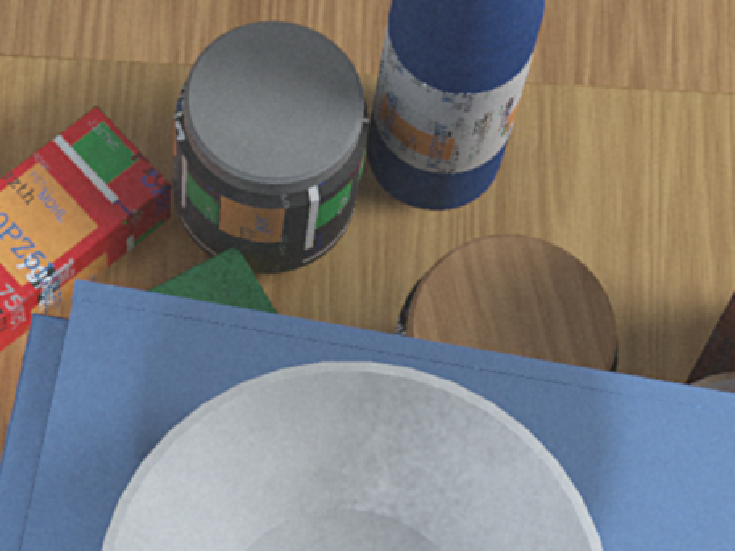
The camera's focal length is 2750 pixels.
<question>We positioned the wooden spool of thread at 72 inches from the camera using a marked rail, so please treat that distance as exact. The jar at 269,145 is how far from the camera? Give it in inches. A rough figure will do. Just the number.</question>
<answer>44</answer>
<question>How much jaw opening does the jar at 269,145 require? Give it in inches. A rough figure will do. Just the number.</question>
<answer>3</answer>
